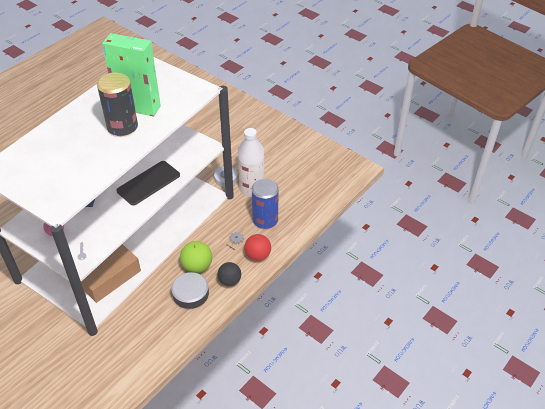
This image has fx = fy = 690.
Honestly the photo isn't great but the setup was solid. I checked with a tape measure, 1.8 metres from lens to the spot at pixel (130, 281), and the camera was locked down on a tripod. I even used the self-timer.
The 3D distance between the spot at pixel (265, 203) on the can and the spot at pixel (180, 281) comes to 0.31 metres.
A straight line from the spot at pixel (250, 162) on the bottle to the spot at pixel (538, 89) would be 1.43 metres long.
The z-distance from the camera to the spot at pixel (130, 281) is 1.8 metres.
